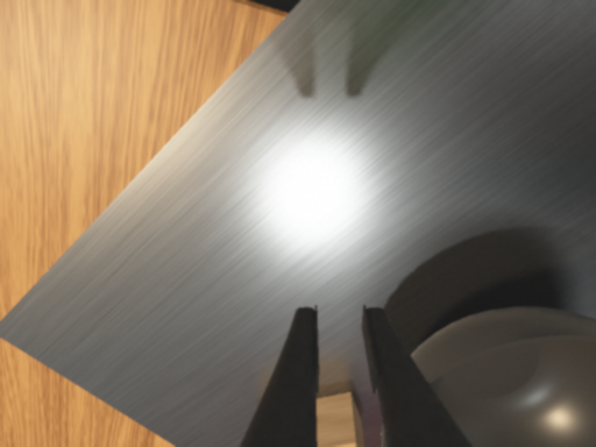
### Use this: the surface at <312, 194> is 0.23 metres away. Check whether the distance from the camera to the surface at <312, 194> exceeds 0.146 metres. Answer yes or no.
Yes

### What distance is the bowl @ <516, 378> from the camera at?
0.285 metres

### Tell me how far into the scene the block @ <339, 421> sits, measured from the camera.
0.282 metres

